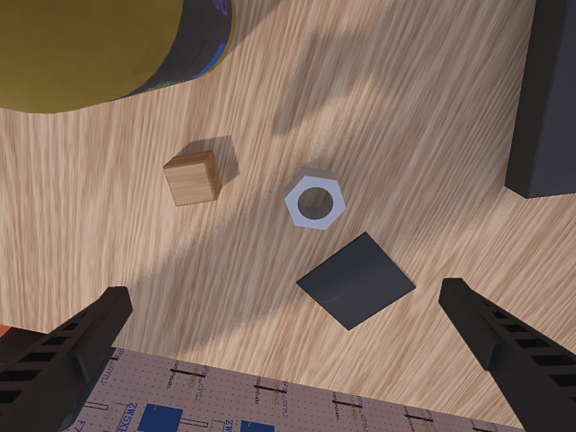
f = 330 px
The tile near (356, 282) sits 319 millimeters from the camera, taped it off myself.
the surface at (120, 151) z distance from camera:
263 millimeters
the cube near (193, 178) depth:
241 millimeters
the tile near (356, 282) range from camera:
319 millimeters
